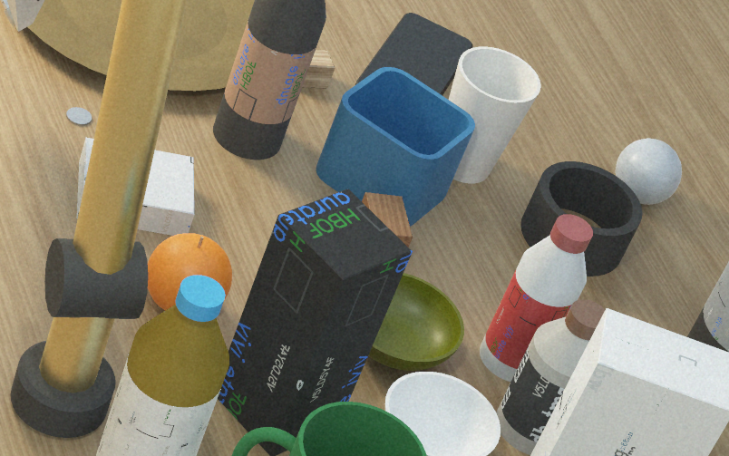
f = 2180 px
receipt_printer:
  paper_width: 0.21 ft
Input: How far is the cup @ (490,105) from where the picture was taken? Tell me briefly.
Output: The camera is separated from the cup @ (490,105) by 6 ft.
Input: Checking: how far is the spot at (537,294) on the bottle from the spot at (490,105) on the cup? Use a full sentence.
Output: Going straight from the spot at (537,294) on the bottle to the spot at (490,105) on the cup covers 0.7 ft.
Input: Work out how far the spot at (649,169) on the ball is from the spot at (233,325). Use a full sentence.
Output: Going straight from the spot at (649,169) on the ball to the spot at (233,325) covers 1.4 ft.
